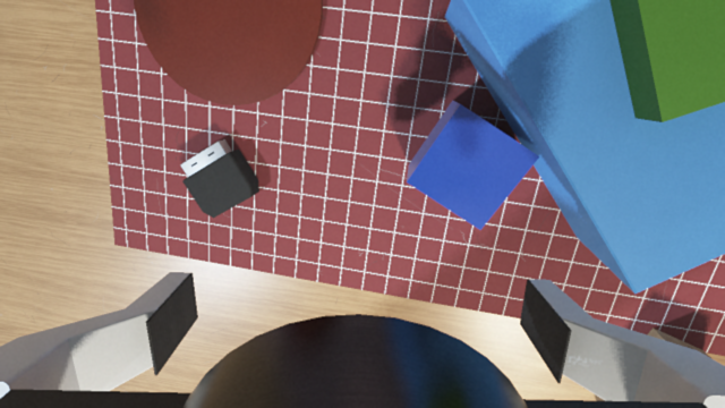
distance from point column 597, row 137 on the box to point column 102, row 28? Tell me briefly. 9.7 in
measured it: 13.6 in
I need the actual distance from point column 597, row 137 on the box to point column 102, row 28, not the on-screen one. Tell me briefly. It comes to 13.6 in.
